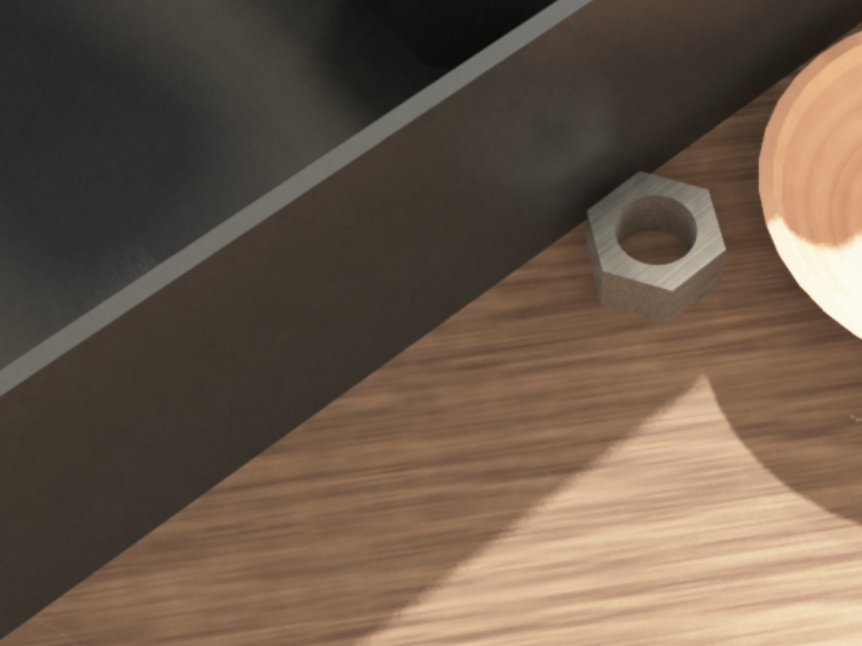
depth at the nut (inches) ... 17.6
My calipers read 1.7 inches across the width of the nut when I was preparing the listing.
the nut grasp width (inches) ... 1.7
